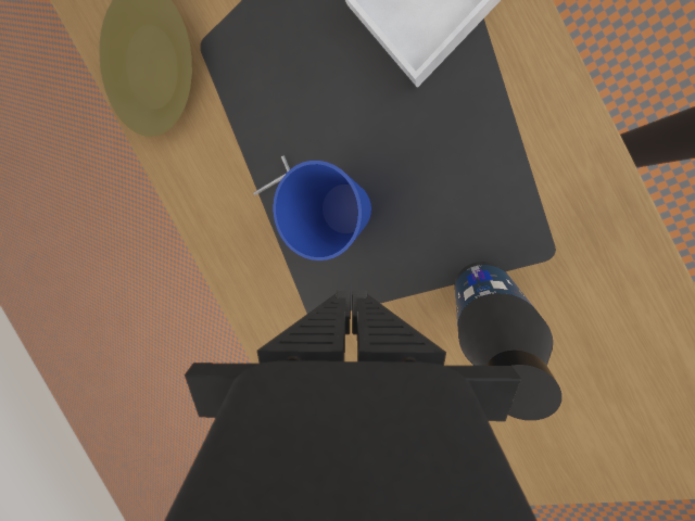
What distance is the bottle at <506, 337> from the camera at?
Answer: 147 millimetres.
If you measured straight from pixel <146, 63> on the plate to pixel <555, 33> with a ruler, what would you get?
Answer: 482 millimetres.
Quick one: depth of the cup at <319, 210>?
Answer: 314 millimetres.
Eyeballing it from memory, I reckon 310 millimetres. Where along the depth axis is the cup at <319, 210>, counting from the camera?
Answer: 314 millimetres.
